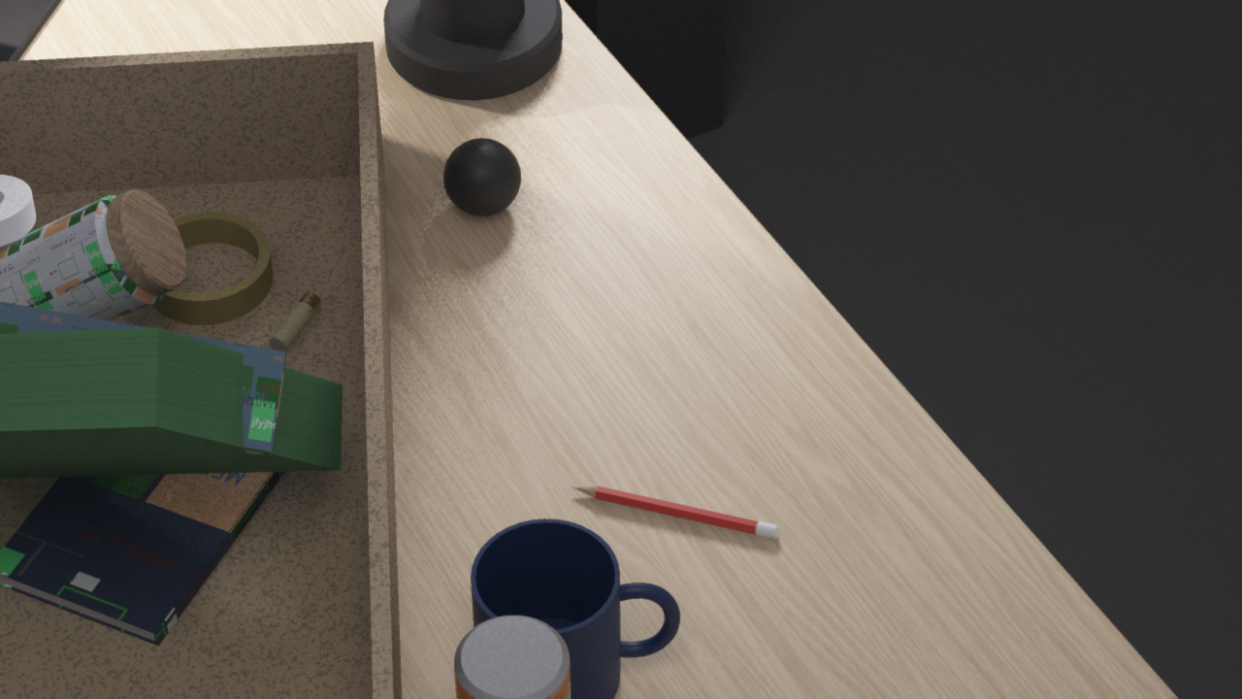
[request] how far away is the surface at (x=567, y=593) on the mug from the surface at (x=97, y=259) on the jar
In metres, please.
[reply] 0.38 m
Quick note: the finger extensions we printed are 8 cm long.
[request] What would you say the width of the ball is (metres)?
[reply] 0.06 m
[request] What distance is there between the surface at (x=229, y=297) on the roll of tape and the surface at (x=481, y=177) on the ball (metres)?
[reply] 0.2 m
